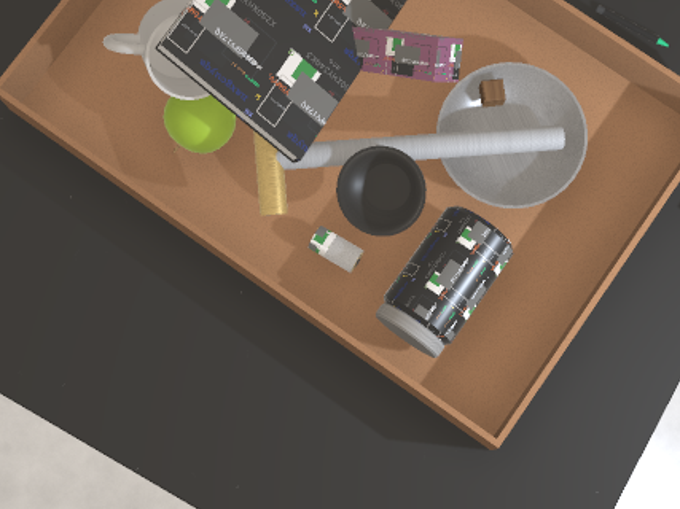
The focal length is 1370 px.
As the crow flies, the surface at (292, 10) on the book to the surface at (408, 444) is 0.44 meters.
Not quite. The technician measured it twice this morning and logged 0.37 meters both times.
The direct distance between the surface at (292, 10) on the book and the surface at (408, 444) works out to 0.37 meters.
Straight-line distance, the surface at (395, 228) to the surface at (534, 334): 0.15 meters.
